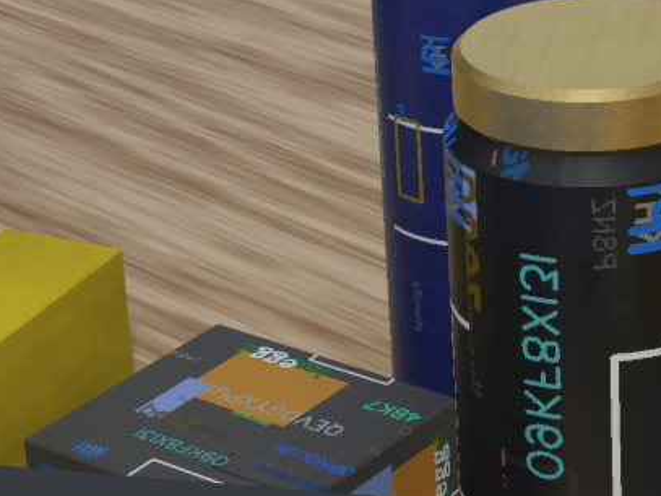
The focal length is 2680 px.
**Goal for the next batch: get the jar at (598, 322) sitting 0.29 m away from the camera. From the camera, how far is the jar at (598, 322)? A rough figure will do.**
Measured from the camera, the jar at (598, 322) is 0.57 m away.

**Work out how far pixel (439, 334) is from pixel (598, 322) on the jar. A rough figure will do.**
Pixel (598, 322) on the jar and pixel (439, 334) are 0.13 m apart.

